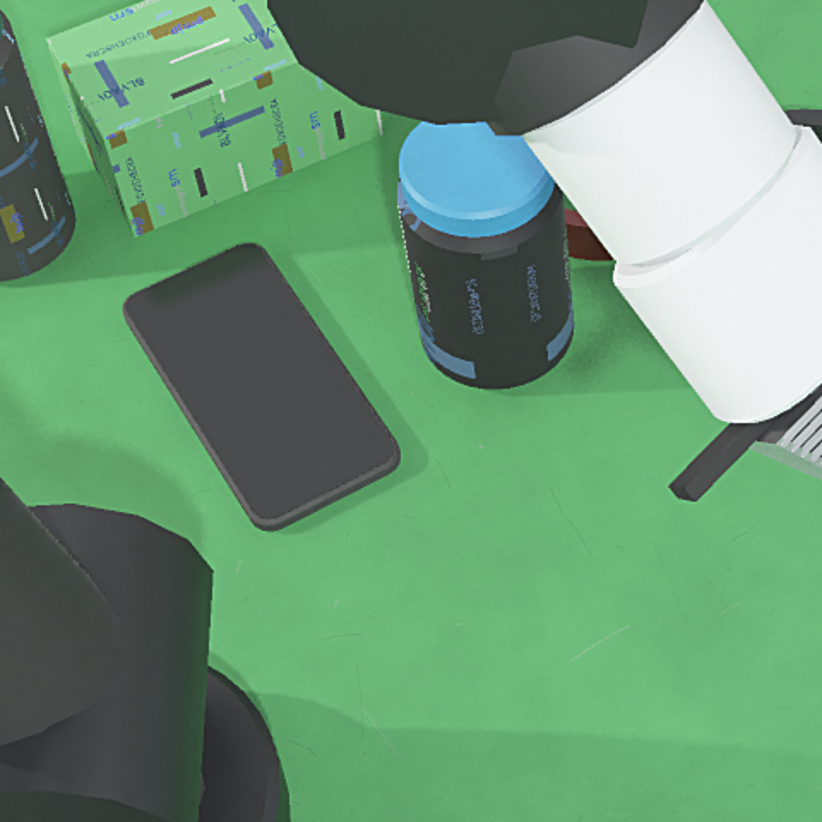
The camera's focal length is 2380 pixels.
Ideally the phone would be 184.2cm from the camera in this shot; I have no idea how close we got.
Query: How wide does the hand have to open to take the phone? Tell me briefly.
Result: It measures about 7cm.
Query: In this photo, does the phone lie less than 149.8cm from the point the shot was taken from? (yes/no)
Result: yes
